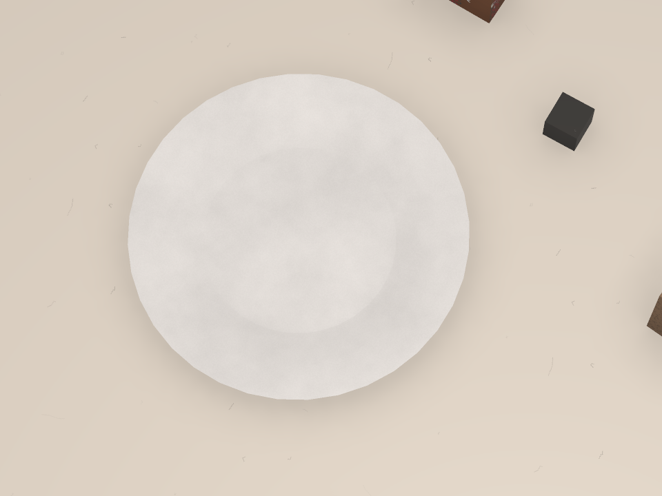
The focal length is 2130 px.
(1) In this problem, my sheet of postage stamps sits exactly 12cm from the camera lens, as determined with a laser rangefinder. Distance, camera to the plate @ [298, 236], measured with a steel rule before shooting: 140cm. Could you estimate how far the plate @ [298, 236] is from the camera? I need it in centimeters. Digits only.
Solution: 140
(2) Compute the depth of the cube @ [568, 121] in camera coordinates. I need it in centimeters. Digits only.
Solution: 140
